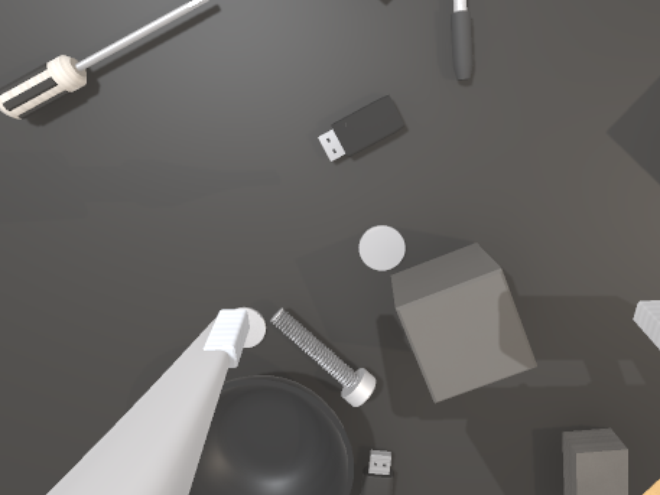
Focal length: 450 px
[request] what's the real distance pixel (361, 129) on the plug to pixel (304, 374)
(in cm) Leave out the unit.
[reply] 14
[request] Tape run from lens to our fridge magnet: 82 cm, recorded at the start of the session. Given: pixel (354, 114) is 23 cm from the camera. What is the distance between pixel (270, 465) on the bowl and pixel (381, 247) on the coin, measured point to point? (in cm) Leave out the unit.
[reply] 15
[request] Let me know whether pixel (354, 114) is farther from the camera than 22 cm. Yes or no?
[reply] yes
